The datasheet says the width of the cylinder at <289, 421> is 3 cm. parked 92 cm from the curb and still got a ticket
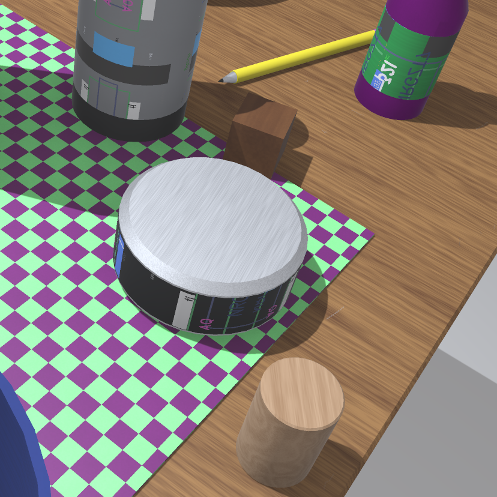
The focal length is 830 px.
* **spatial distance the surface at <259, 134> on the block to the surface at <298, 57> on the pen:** 11 cm
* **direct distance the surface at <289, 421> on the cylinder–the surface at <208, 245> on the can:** 9 cm
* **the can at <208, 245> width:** 8 cm
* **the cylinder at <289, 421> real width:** 3 cm
